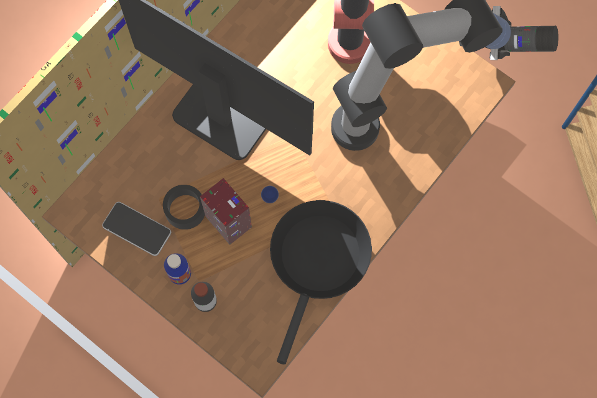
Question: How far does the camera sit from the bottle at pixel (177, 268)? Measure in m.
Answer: 2.33

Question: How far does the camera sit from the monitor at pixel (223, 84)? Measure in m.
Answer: 2.31

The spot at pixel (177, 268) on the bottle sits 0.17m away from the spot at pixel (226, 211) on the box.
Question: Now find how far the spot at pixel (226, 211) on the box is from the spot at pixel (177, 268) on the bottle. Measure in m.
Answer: 0.17

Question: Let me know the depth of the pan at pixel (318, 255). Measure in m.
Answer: 2.38

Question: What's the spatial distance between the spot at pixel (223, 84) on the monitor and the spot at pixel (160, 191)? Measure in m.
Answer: 0.34

